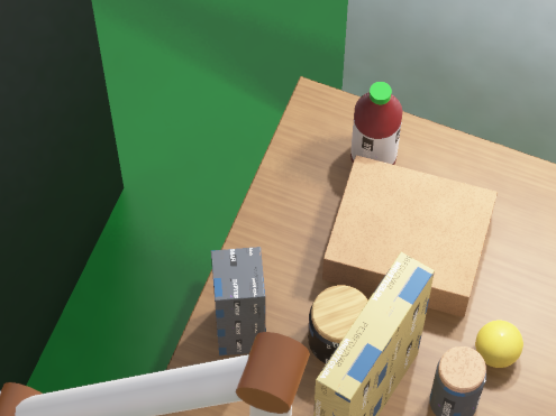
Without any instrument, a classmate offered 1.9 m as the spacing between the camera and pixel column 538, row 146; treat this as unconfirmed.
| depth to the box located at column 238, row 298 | 2.25 m. |
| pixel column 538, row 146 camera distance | 3.04 m. |
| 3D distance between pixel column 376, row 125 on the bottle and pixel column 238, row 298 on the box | 0.35 m. |
